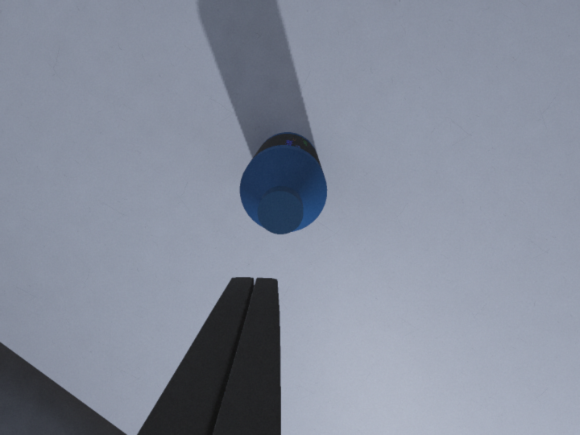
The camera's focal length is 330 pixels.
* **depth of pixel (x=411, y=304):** 43.1cm
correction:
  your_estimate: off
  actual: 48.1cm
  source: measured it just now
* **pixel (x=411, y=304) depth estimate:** 48.1cm
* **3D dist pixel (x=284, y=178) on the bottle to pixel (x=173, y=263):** 27.6cm
